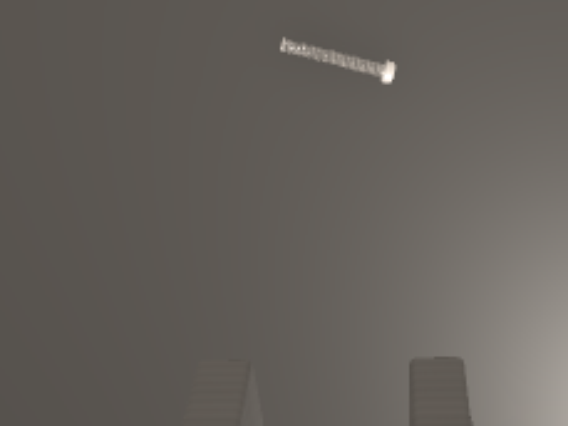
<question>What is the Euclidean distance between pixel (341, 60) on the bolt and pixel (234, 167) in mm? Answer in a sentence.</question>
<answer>A straight line from pixel (341, 60) on the bolt to pixel (234, 167) would be 35 millimeters long.</answer>
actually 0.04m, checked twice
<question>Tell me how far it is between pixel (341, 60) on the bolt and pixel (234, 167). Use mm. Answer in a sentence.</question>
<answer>The vector from pixel (341, 60) on the bolt to pixel (234, 167) has a length of 40 millimeters.</answer>
